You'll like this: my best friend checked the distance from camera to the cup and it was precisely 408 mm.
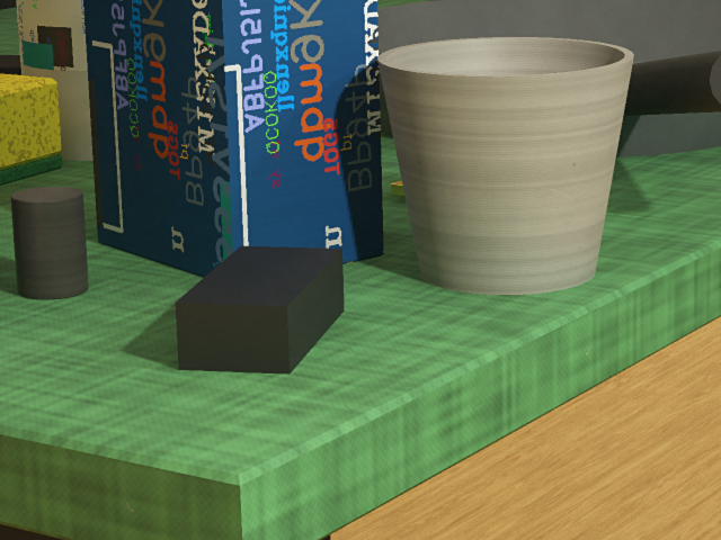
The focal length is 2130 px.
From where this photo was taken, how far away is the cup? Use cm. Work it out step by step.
Depth = 40.8 cm (as stated)
There's nothing to calculate: the depth is 40.8 cm.
